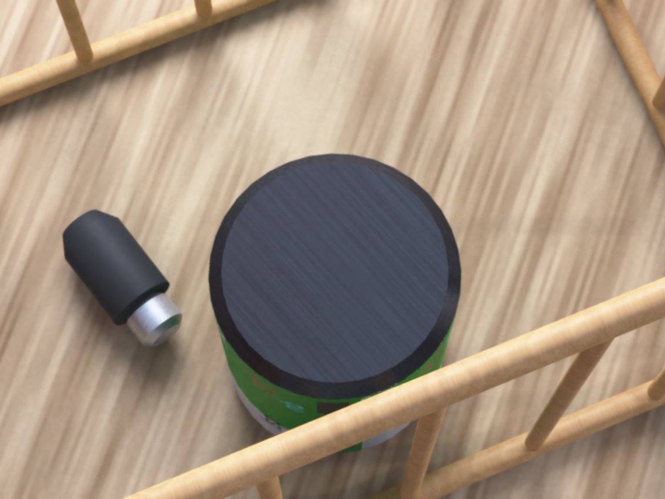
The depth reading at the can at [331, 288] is 54.9 cm.
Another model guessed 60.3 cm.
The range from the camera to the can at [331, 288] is 54.9 cm.
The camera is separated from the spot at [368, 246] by 55.2 cm.
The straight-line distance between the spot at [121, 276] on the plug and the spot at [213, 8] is 10.7 cm.
